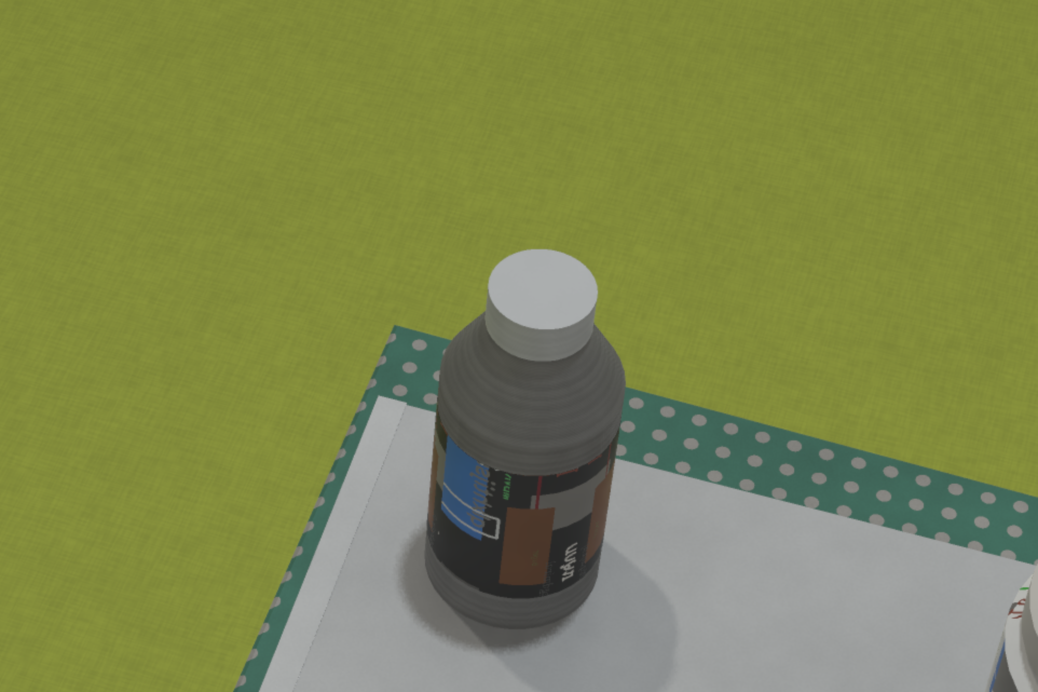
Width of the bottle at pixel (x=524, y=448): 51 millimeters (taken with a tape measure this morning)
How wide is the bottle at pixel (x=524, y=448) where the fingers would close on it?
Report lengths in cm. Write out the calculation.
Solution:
Real size ≈ 5.1 cm (your figure)
No estimate is needed, so the answer is 5.1 cm.
